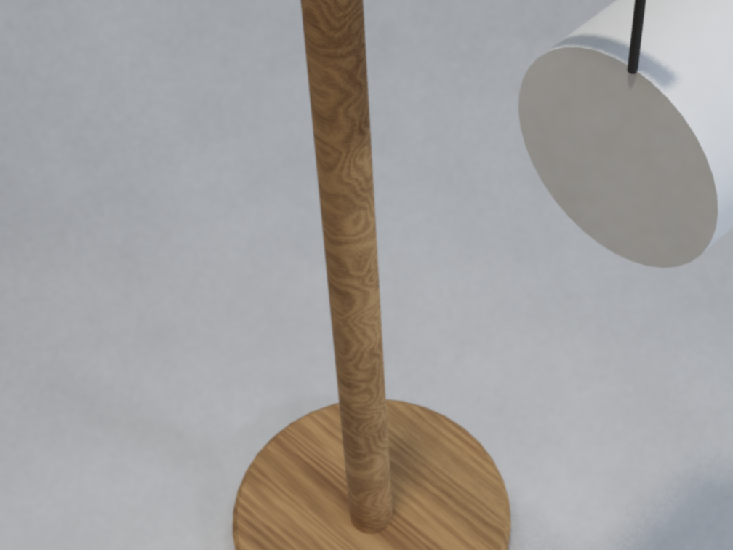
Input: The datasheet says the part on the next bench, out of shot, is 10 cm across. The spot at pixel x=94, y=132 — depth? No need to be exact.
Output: Somewhere near 124 cm.
